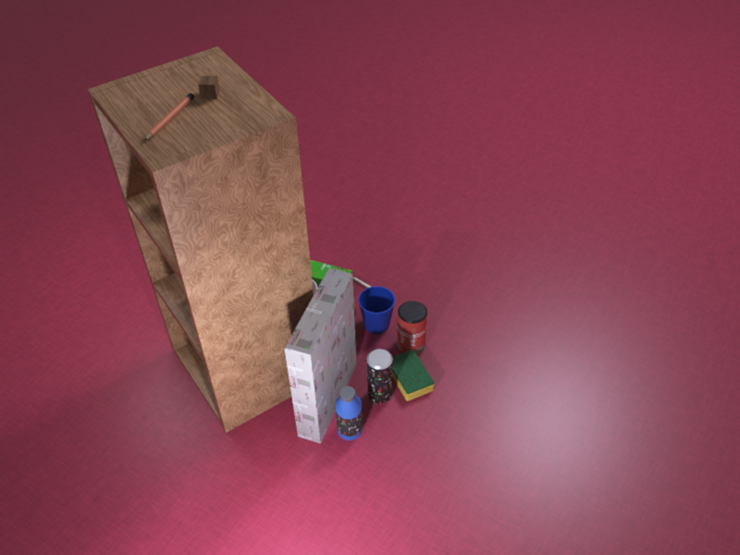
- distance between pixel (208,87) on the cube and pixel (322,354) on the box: 527 millimetres
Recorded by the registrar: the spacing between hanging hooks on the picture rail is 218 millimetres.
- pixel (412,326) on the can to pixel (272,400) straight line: 342 millimetres
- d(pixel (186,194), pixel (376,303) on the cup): 727 millimetres
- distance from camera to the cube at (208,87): 1189 millimetres
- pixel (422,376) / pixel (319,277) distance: 384 millimetres
